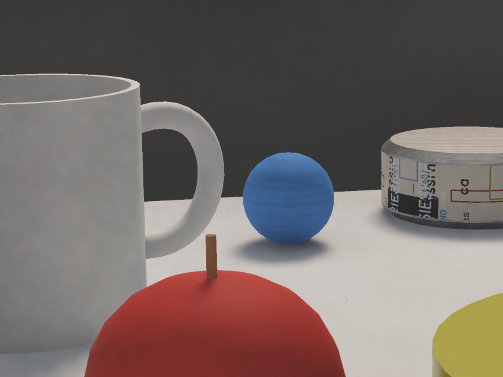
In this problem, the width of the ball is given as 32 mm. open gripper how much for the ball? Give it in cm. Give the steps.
True size = 3.2 cm, as given
There's nothing to calculate: the width is 3.2 cm.
